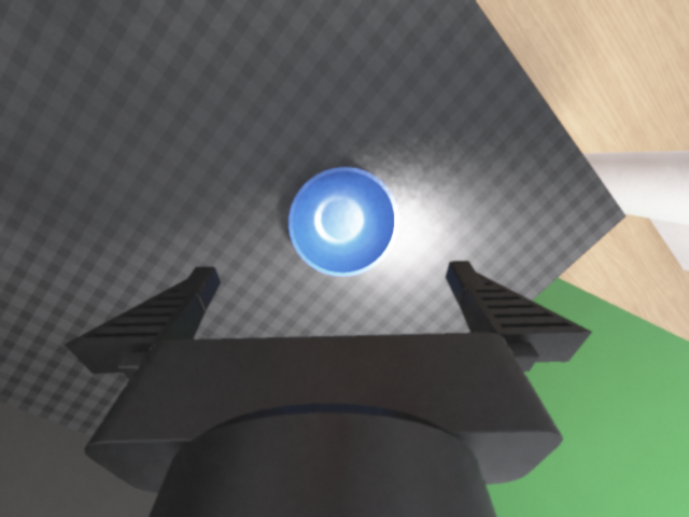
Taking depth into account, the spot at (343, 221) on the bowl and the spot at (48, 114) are 238 millimeters apart.
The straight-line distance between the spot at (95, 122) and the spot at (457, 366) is 293 millimeters.
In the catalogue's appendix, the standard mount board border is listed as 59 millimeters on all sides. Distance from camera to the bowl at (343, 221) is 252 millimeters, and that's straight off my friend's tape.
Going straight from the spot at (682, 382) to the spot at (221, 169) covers 715 millimeters.
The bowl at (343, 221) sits 252 millimeters from the camera.
